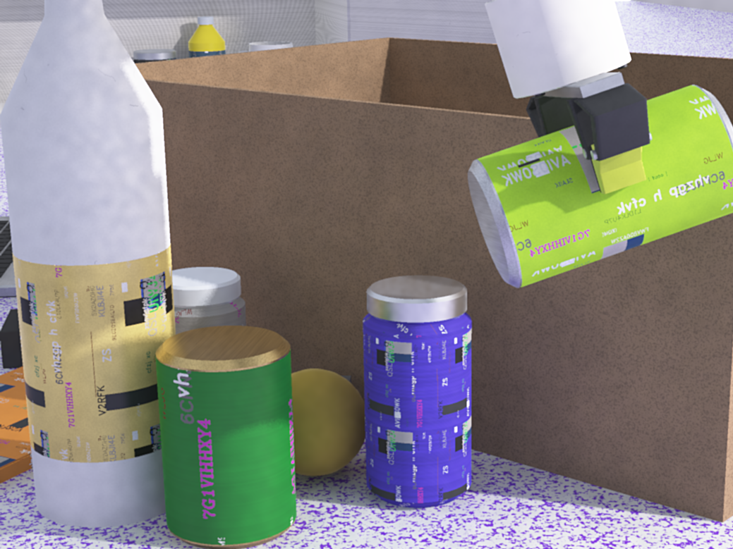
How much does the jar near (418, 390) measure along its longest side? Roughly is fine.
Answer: Maybe 14 centimetres.
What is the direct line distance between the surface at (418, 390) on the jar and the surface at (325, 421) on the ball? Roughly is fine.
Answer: About 7 centimetres apart.
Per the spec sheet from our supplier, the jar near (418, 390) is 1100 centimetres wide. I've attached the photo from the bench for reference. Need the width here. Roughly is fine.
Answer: It looks closer to 6 centimetres, so I'd double-check that 1100 centimetres.
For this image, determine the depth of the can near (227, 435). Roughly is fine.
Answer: It's roughly 74 centimetres from the lens.
